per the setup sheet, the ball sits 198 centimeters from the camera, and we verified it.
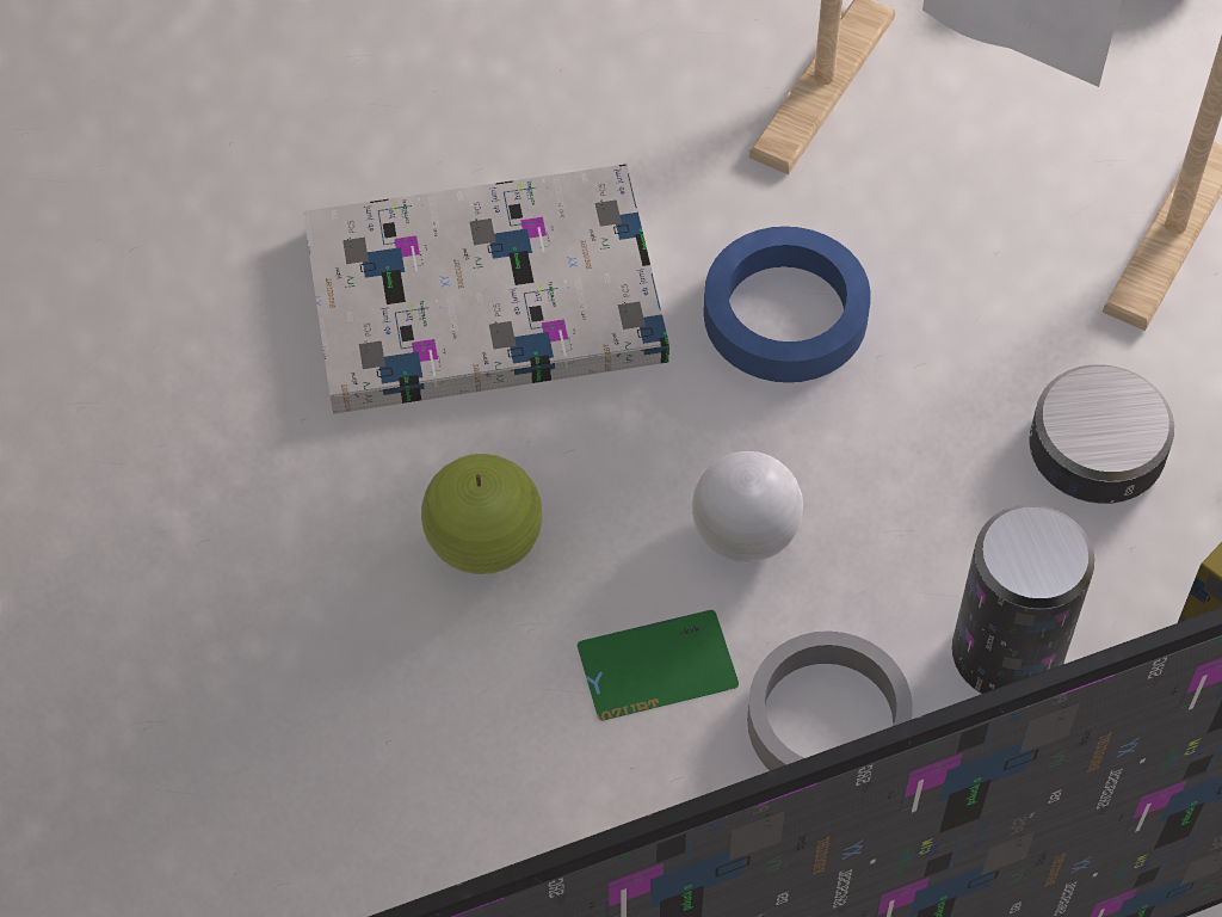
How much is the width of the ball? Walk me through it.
Depth ≈ 198.0 cm (from the question)
Endpoints: (692, 506), (802, 506)
Apparent size = 802 − 692 = 110 px
Focal length ≈ 2460 px
True size = depth × apparent size ÷ focal length = 198.0 × 110 ÷ 2460 = 8.9 cm
